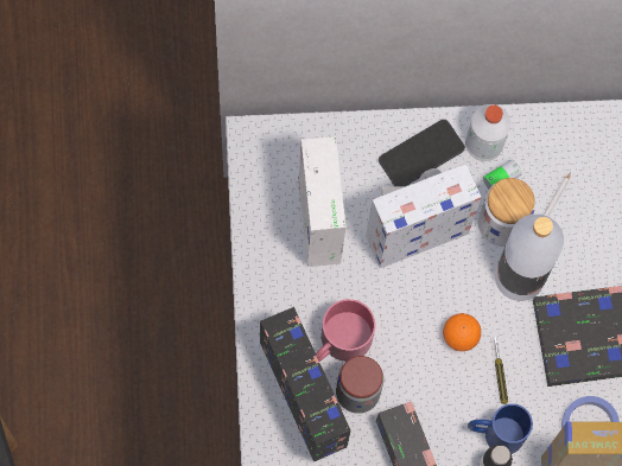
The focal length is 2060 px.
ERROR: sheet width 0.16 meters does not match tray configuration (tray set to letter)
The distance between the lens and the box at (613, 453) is 3.2 meters.
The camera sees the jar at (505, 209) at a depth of 3.48 meters.
